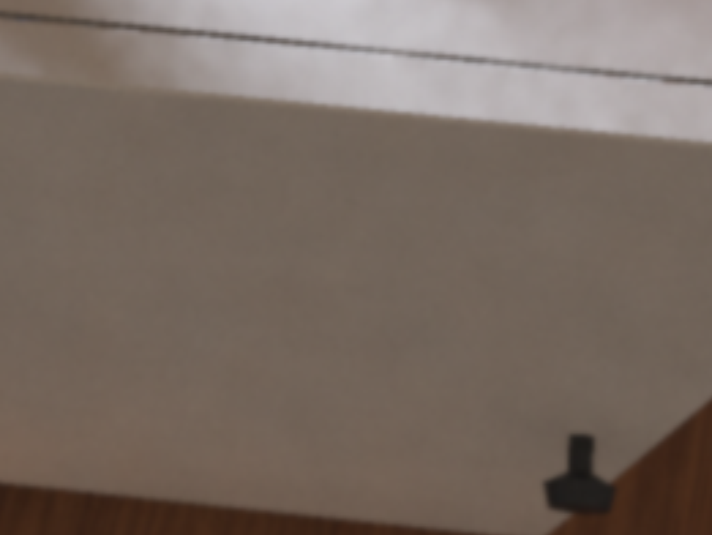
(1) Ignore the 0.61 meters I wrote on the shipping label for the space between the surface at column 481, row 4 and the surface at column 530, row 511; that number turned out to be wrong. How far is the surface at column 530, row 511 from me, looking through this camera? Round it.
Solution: 0.82 meters.
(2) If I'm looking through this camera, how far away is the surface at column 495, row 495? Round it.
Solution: 0.78 meters.
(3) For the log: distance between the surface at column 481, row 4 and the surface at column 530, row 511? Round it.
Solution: 0.52 meters.
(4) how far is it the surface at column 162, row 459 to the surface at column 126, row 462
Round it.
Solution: 0.03 meters.
